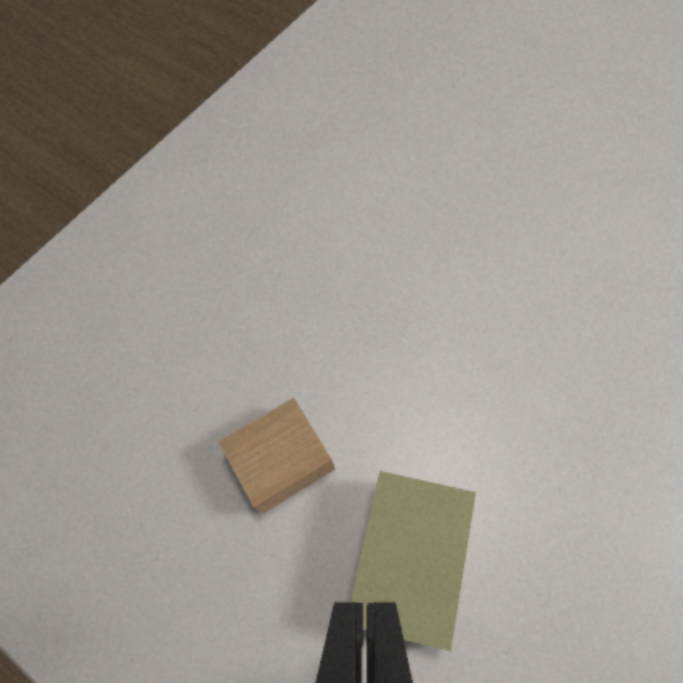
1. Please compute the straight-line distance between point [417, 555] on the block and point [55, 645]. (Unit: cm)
18.3 cm.
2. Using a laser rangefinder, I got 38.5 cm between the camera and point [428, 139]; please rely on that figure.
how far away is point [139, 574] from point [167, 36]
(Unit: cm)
183.7 cm.
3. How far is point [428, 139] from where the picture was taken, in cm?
38.5 cm.
